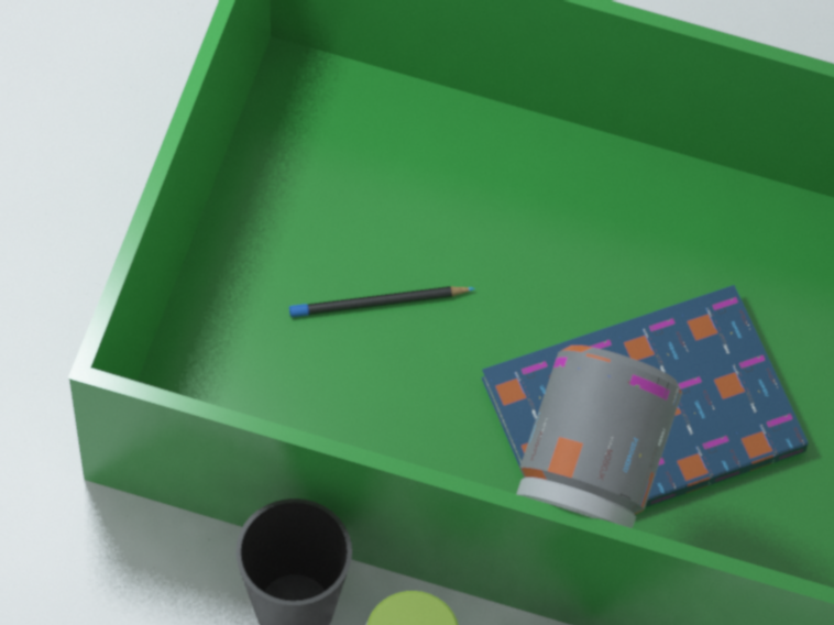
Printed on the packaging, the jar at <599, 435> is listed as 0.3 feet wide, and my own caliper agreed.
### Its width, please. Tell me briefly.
Measured across, the jar at <599, 435> comes to 0.3 feet.

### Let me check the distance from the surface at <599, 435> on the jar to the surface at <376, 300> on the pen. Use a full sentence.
The surface at <599, 435> on the jar and the surface at <376, 300> on the pen are 1 foot apart.

